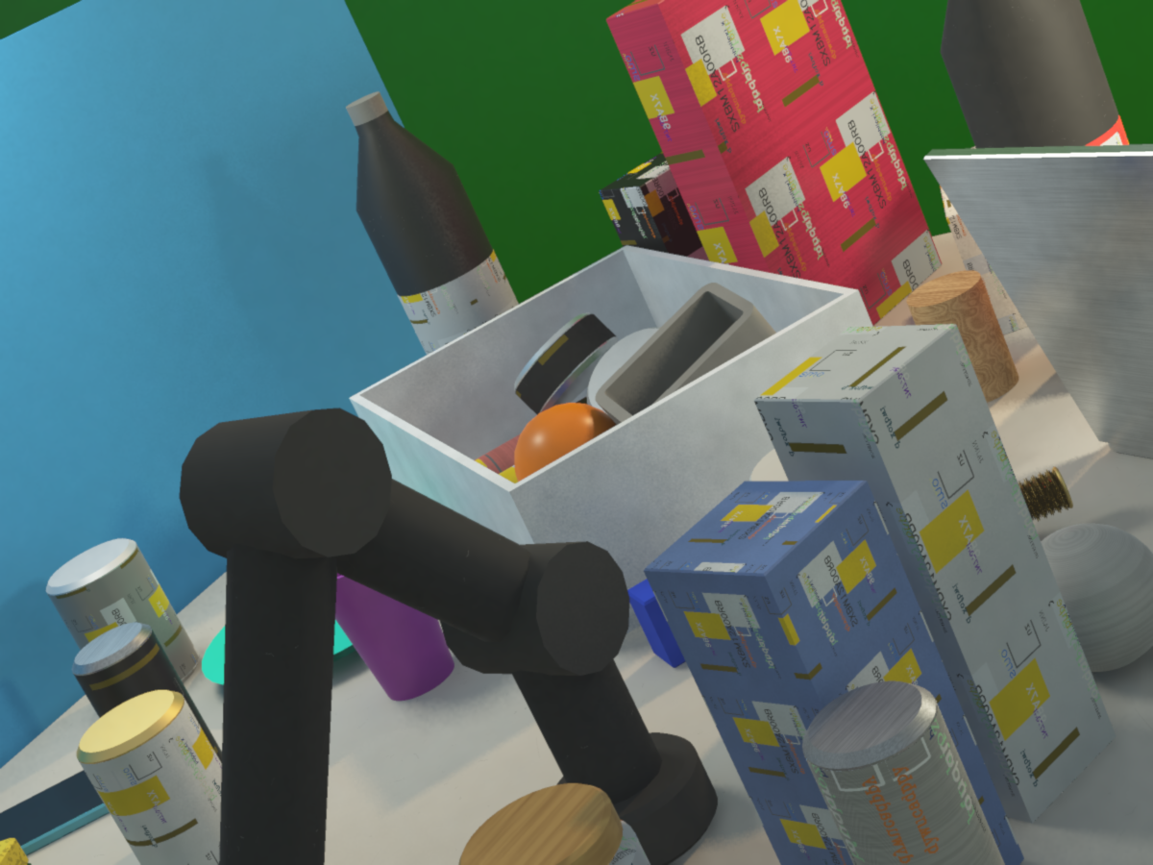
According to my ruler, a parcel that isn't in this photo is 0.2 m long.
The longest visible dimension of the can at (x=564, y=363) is 0.08 m.
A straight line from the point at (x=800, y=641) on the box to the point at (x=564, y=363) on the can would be 0.7 m long.
